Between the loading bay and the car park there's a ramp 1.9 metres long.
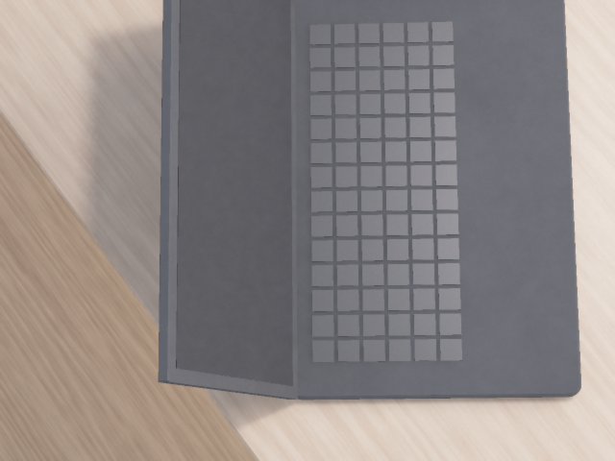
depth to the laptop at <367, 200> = 1.04 metres
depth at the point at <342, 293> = 1.03 metres
